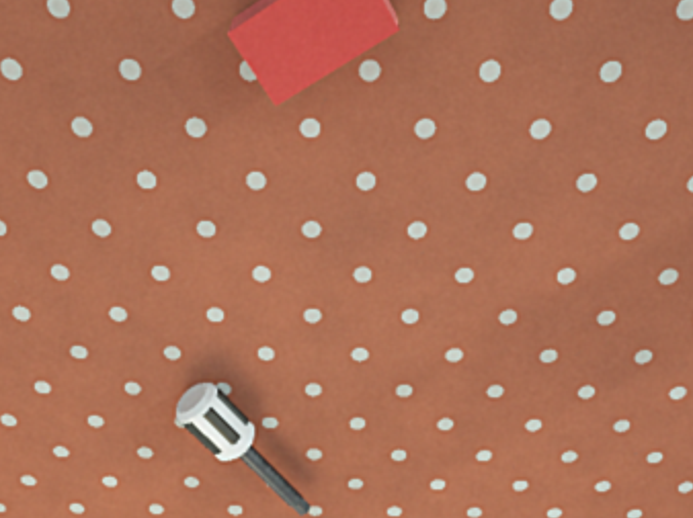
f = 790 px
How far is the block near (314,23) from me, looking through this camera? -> Approximately 30.5 cm.
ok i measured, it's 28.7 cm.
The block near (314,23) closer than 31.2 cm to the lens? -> Yes.
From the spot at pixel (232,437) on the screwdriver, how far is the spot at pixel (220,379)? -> Approximately 3.1 cm.
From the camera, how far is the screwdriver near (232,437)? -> Approximately 38.5 cm.
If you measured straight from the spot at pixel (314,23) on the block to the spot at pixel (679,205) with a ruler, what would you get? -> Approximately 17.7 cm.
